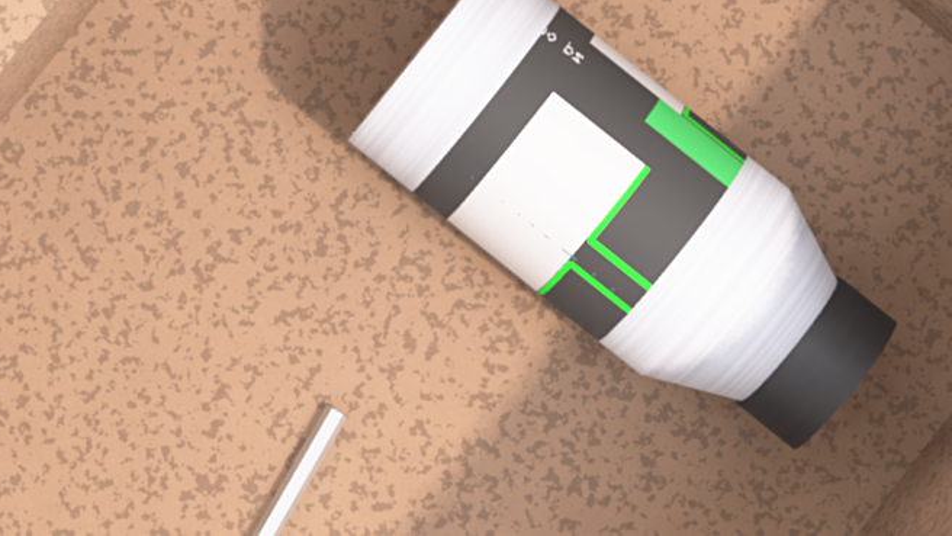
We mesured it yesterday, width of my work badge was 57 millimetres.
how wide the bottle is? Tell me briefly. About 43 millimetres.
